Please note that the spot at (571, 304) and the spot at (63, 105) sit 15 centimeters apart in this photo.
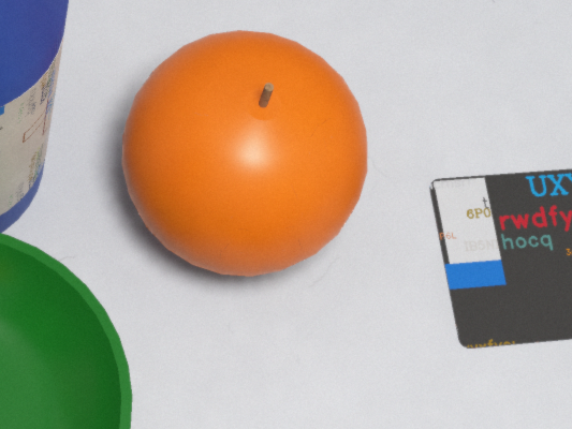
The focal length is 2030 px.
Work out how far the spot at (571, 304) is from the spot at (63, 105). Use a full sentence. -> The vector from the spot at (571, 304) to the spot at (63, 105) has a length of 15 centimeters.
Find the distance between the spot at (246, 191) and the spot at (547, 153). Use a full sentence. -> The Euclidean distance from the spot at (246, 191) to the spot at (547, 153) measures 11.6 centimeters.
